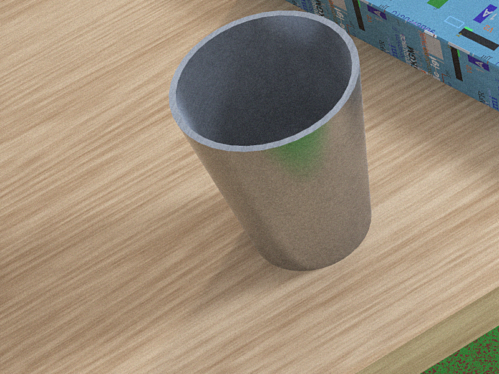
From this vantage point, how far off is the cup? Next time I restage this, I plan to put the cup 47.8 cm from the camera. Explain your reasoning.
Real size ≈ 7.2 cm
Endpoints: (215, 185), (361, 92)
Apparent size = √((361 − 215)² + (185 − 92)²) = 173 px
Focal length ≈ 1400 px
Depth = focal length × real size ÷ apparent size = 1400 × 7.2 ÷ 173 = 58.3 cm
